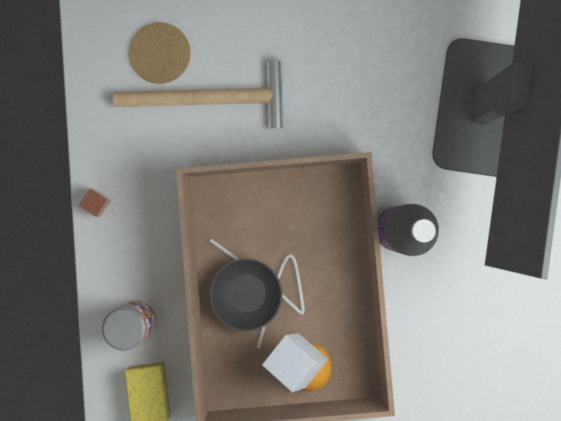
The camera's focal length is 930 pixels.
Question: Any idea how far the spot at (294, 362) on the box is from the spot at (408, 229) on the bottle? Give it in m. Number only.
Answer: 0.27

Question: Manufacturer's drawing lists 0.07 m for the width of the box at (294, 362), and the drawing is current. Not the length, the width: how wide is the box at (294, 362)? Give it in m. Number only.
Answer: 0.07

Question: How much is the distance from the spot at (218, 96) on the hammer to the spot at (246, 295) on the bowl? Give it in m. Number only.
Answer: 0.31

